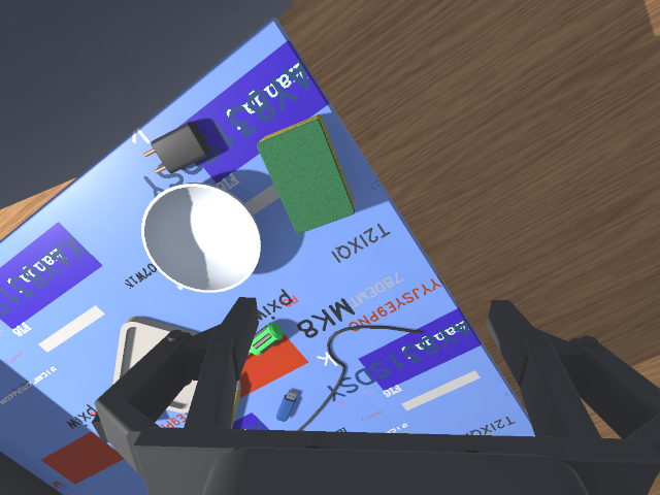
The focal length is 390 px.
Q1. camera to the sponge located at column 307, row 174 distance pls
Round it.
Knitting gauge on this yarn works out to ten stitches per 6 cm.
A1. 37 cm

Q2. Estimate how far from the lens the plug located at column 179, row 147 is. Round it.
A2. 39 cm

